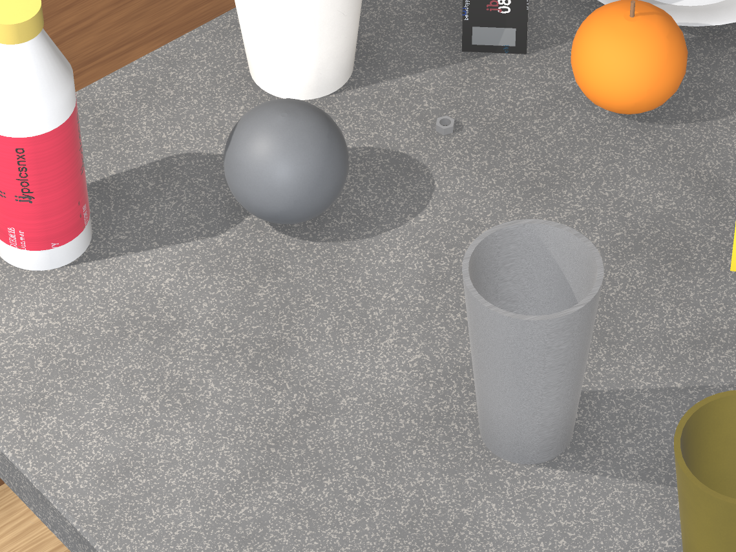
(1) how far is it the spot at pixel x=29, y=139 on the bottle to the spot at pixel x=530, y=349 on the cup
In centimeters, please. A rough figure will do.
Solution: ~29 cm.
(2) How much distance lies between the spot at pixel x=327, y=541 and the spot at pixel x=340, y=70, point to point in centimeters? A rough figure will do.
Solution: ~32 cm.
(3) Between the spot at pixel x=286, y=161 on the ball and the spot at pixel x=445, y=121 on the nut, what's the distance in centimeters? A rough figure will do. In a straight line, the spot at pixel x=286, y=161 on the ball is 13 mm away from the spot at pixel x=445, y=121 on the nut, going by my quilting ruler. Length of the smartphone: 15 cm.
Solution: It looks closer to 13 cm, so I'd double-check that 13 mm.
